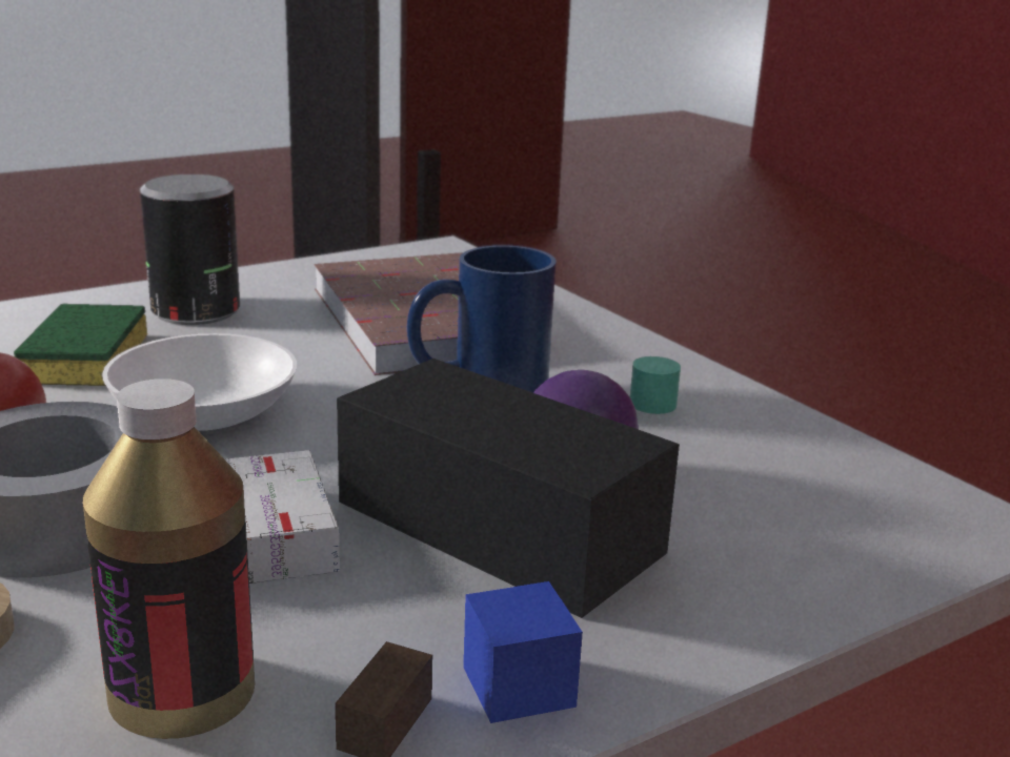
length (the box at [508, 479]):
7.6 inches
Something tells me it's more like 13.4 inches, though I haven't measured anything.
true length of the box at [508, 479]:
7.6 inches
